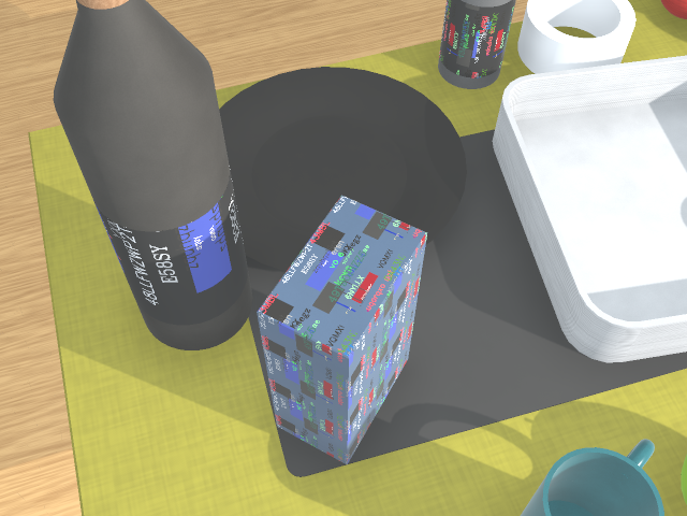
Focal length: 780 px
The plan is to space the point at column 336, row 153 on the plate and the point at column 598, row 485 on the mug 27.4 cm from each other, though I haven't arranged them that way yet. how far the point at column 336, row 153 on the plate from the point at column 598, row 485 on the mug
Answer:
36.3 cm
